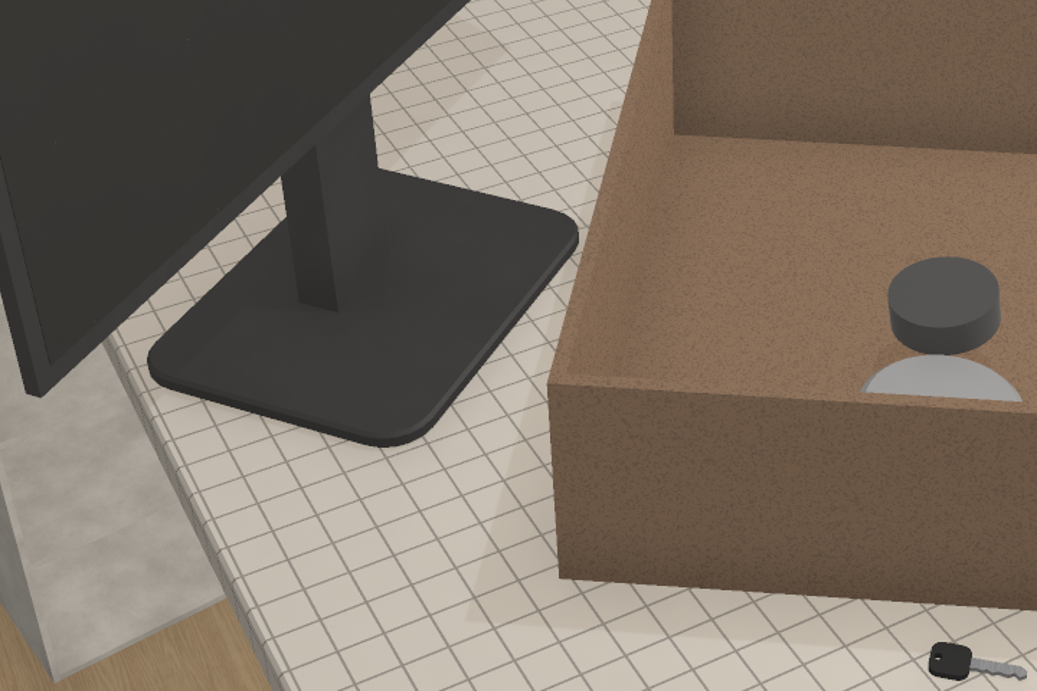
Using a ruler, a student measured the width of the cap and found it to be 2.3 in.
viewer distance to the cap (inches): 41
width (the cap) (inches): 2.3
